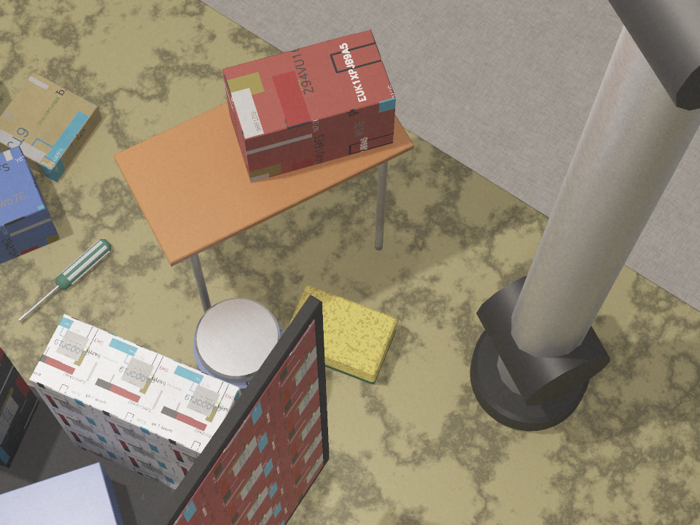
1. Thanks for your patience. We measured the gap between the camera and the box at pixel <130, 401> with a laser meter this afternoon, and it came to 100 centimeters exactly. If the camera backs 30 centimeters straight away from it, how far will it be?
130 centimeters
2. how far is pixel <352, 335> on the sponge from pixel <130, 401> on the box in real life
24.1 centimeters
